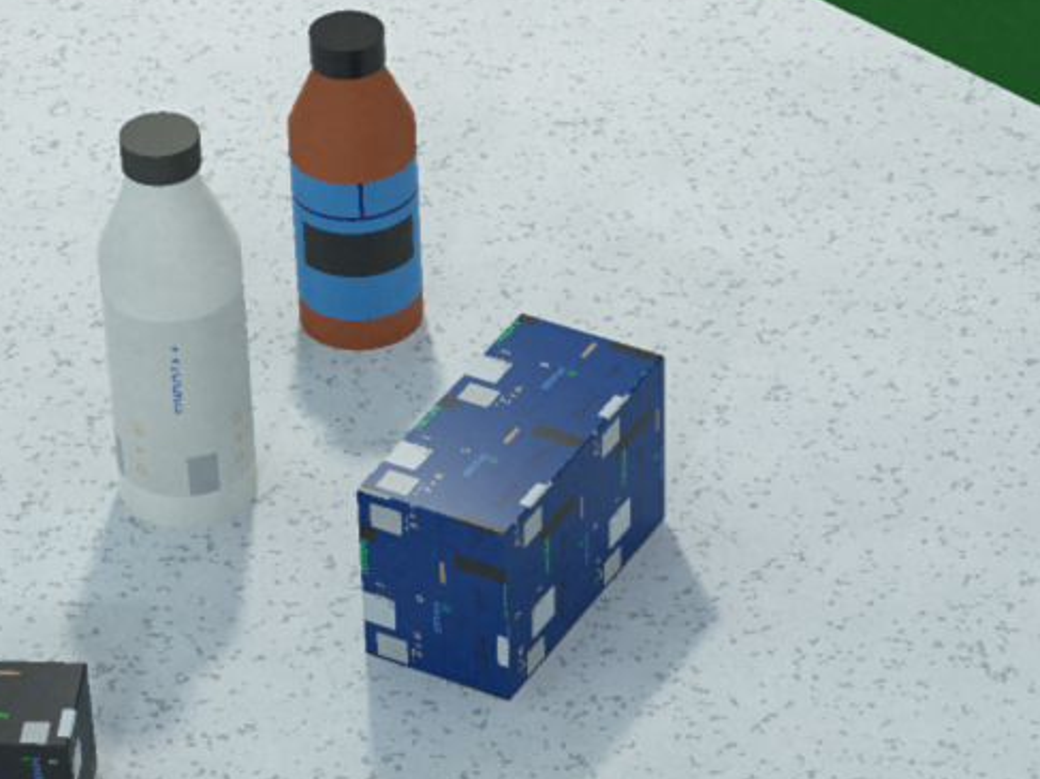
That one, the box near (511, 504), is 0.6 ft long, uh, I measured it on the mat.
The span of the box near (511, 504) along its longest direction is 0.6 ft.
